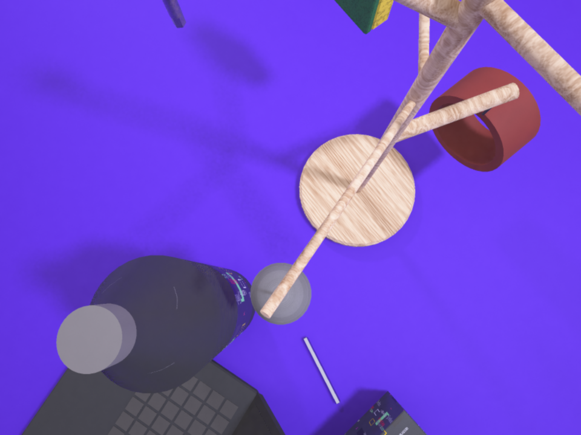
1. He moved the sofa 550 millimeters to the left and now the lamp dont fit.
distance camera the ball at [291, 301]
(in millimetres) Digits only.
233
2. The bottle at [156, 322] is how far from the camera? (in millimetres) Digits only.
206
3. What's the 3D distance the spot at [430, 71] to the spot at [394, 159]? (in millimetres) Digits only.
289
